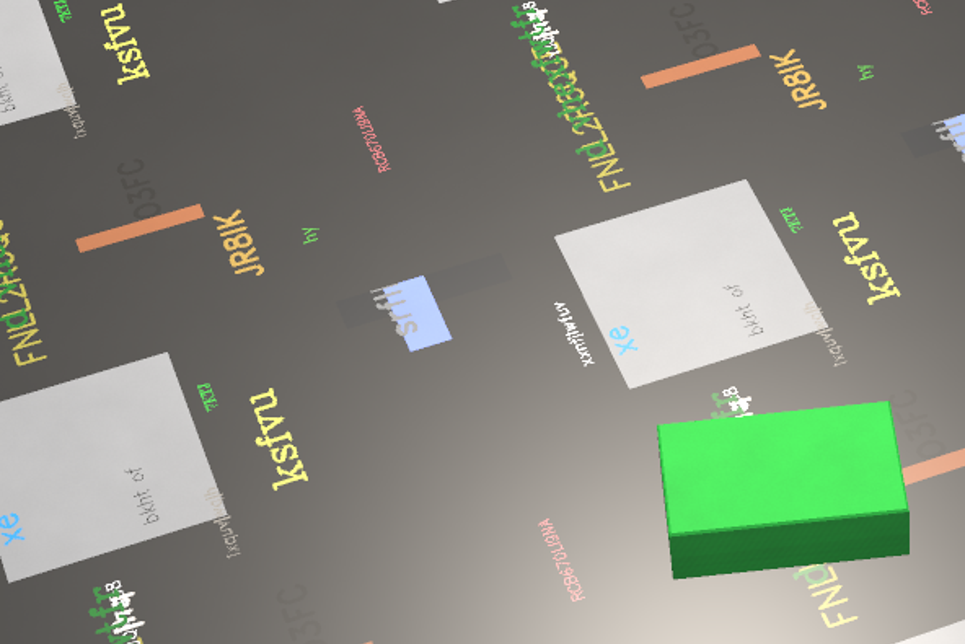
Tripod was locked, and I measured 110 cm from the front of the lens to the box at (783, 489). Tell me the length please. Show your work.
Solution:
Depth = 110.0 cm (your figure)
Opposite edges: (665, 502), (902, 477)
Apparent span = √((902 - 665)² + (502 - 477)²) = 238 px
Focal length ≈ 3300 px
True span = depth × apparent span / focal length = 110.0 × 238 / 3300 = 7.9 cm
